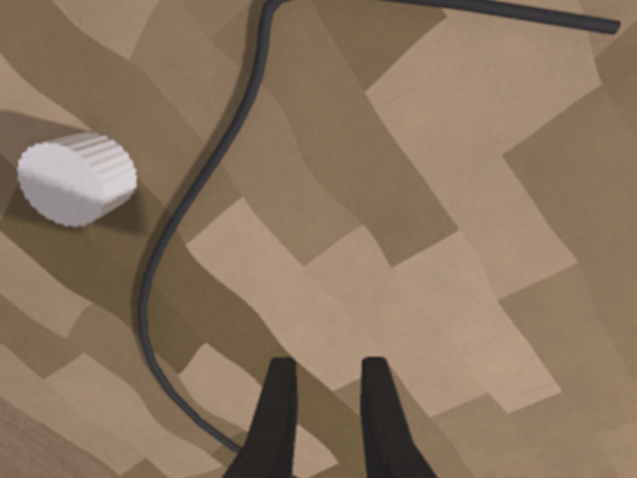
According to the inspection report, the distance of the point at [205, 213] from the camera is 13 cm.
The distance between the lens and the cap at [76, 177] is 11 cm.
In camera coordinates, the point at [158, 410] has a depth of 18 cm.
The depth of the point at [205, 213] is 13 cm.
